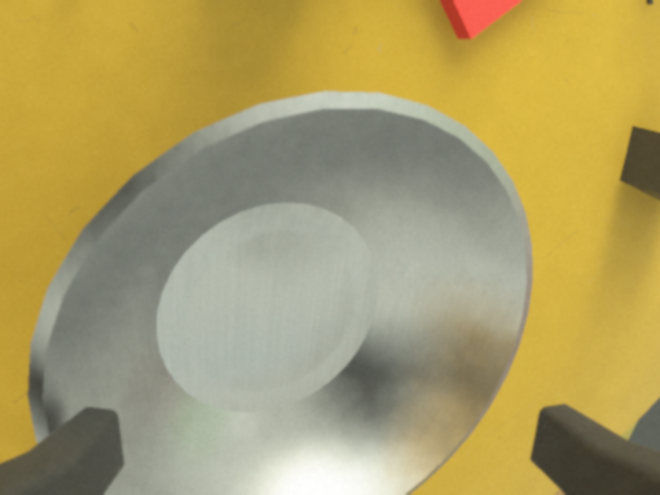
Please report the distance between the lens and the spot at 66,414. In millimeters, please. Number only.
81
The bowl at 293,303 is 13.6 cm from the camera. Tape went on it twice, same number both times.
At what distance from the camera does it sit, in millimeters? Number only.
136
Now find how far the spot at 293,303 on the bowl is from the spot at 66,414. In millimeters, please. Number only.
74
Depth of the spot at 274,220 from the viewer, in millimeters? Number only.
123
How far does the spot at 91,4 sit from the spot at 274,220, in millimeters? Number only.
75
